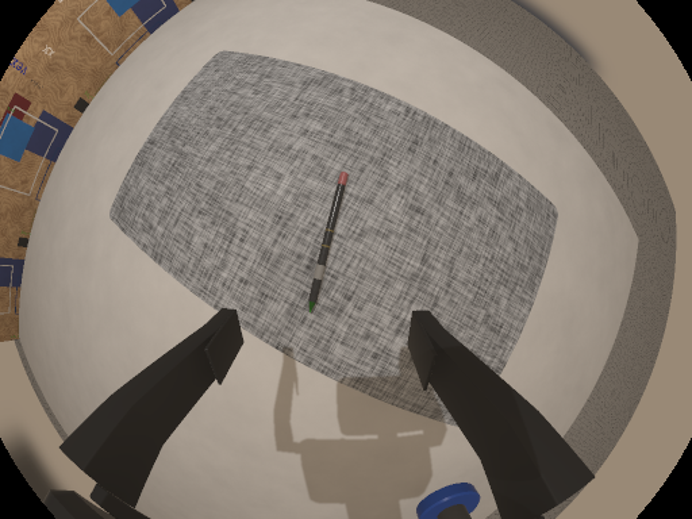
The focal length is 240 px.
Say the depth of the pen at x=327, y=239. 0.206 metres
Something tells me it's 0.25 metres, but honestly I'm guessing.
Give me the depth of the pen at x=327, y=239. 0.206 metres
